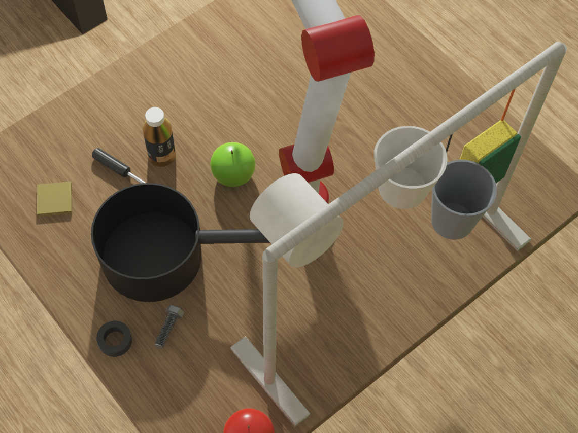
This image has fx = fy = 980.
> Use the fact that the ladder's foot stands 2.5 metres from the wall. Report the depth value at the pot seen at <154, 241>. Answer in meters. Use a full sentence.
The range from the camera to the pot seen at <154, 241> is 1.628 metres.
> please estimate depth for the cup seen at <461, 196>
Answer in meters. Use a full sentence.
The z-distance from the camera to the cup seen at <461, 196> is 1.365 metres.
